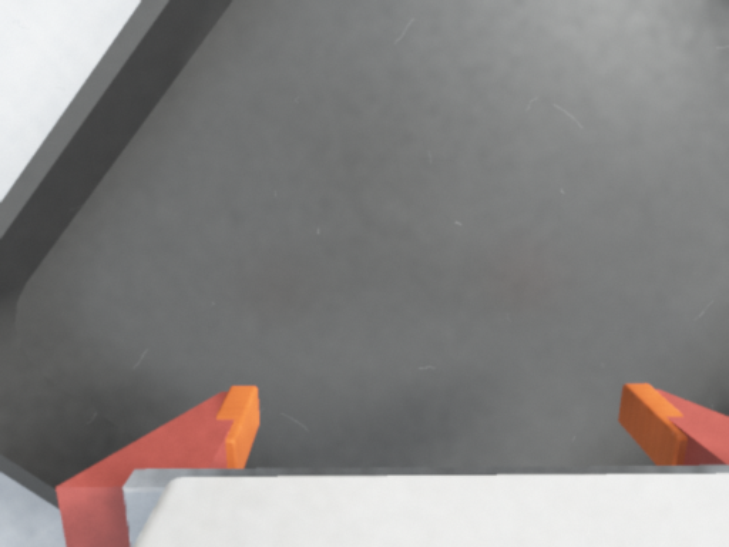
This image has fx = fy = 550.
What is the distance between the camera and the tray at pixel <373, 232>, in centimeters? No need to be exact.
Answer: 17 cm.
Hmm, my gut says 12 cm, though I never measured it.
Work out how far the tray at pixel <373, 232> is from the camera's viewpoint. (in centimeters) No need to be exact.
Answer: 17 cm.
